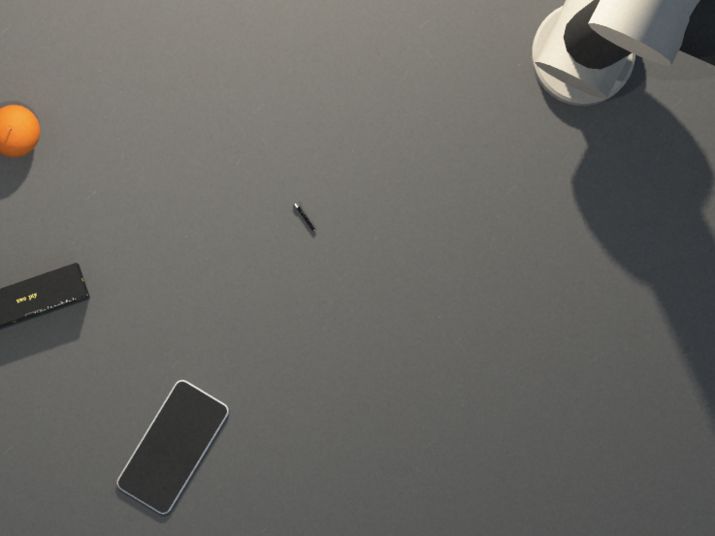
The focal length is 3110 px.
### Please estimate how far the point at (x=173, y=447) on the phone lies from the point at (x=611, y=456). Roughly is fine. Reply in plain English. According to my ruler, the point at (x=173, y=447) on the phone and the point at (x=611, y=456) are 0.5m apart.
Measured in 3D, the distance from the point at (x=173, y=447) on the phone to the point at (x=611, y=456) is 0.5m.

